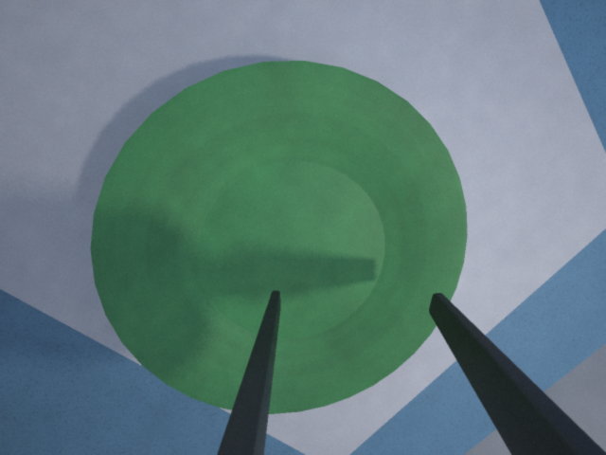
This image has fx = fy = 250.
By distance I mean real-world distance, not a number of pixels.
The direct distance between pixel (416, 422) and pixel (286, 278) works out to 21.1 cm.
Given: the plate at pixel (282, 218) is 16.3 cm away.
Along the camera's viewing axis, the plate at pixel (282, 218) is 16.3 cm out.
